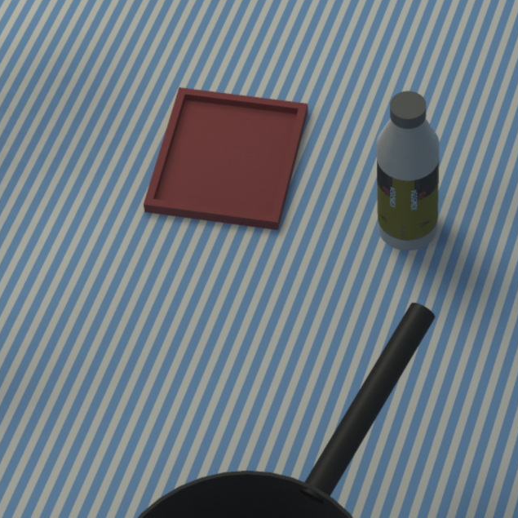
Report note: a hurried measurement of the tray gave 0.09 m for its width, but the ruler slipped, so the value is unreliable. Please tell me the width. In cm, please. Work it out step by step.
Distance from the camera ≈ 188.7 cm
Edges: (160, 148), (293, 167)
Apparent size = sqrt((293 - 160)^2 + (167 - 148)^2) = 134 px
Focal length ≈ 2100 px
Real size = distance from the camera * apparent size / focal length = 188.7 * 134 / 2100 = 12.0 cm
